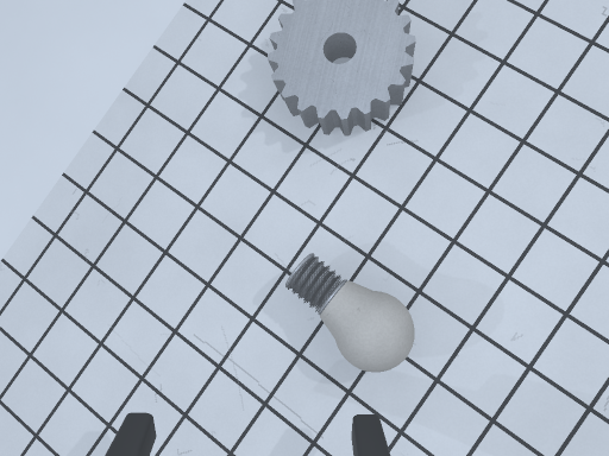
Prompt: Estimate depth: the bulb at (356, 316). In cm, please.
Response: 15 cm

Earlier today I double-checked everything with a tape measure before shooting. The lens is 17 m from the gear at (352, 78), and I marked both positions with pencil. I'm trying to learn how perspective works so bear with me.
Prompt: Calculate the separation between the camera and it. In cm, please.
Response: 17 m can't be right. It looks like about 17 cm.

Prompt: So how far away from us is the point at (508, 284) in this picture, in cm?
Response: 17 cm

